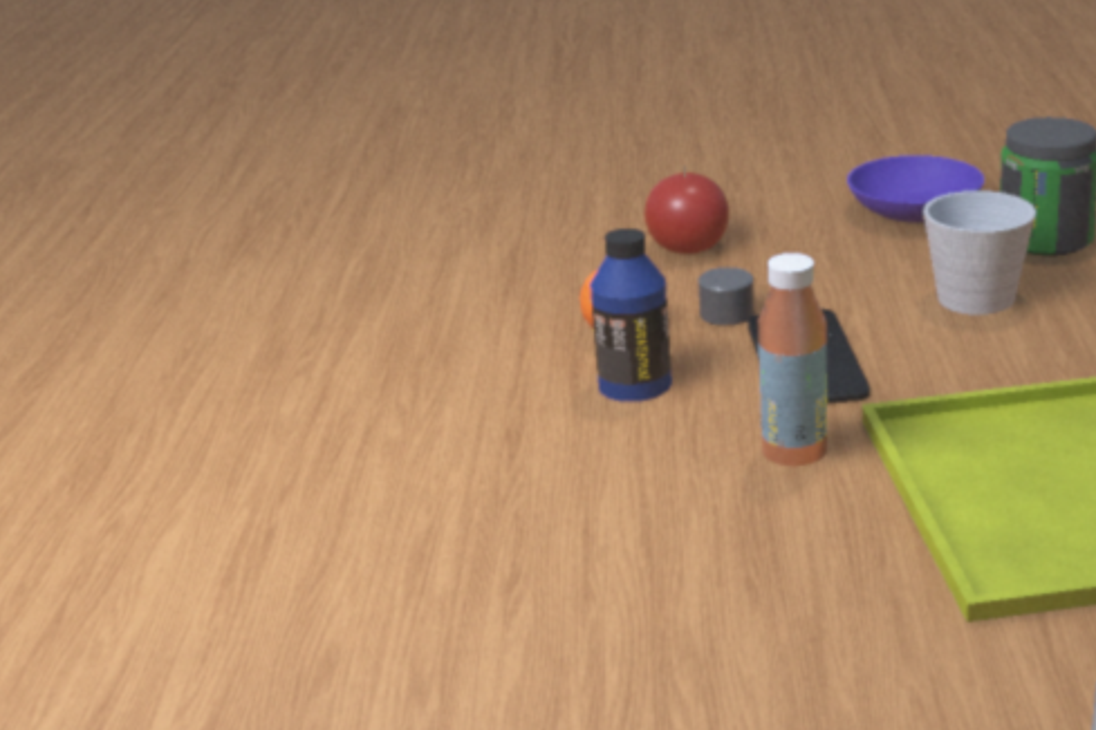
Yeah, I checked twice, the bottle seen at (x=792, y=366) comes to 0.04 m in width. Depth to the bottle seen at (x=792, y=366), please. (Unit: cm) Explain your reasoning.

Physical span = 4.0 cm, as given
Opposite edges: (760, 359), (825, 359)
Span in pixels = 825 - 760 = 65 px
Focal length ≈ 1610 px
Depth = focal length · physical span / span in pixels = 1610 · 4.0 / 65 = 99.1 cm
